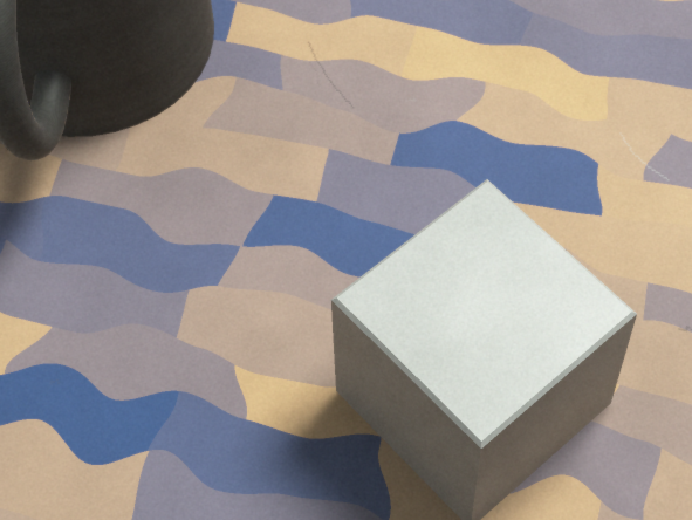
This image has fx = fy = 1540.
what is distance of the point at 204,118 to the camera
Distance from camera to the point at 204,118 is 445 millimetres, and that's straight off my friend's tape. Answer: 445 millimetres.
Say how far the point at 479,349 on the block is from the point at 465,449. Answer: ~23 millimetres.
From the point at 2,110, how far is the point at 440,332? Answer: ~117 millimetres.
